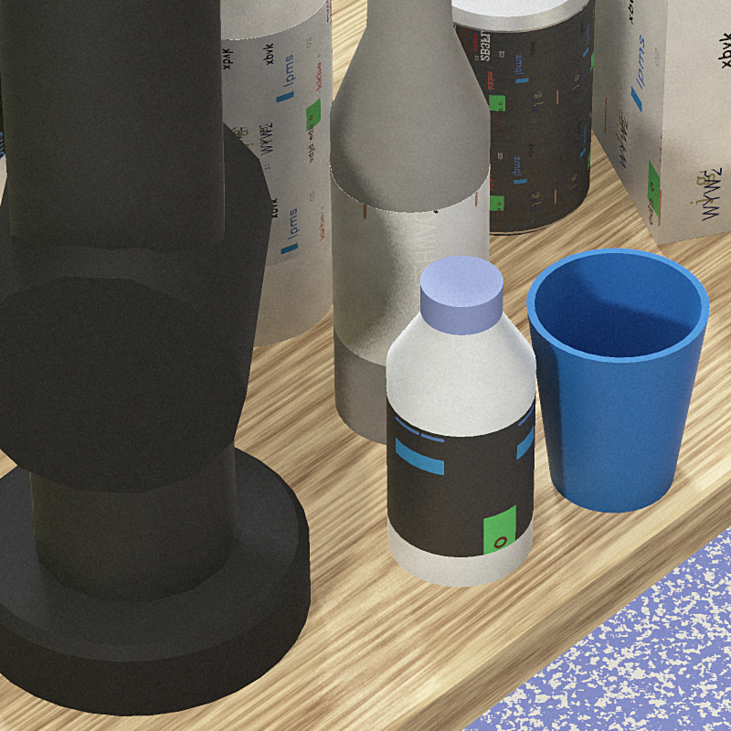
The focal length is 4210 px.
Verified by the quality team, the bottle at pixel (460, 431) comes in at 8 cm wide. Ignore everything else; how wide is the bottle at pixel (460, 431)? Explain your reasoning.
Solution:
Physical size ≈ 8.0 cm, as given
There's nothing to calculate: the width is 8.0 cm.
